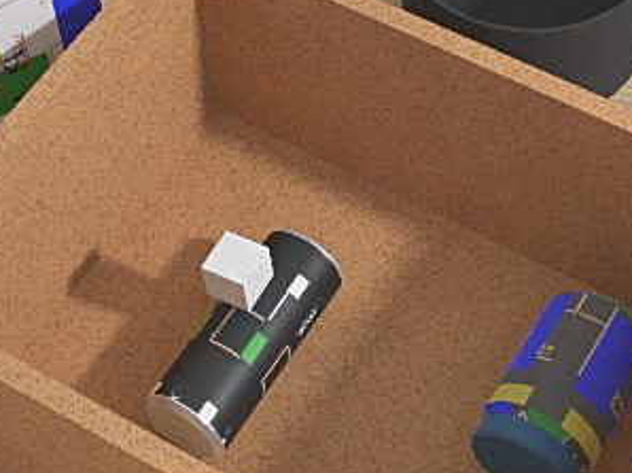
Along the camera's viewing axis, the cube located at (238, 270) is 1042 mm out.
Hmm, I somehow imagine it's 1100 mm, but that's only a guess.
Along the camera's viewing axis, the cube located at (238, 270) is 1042 mm out.
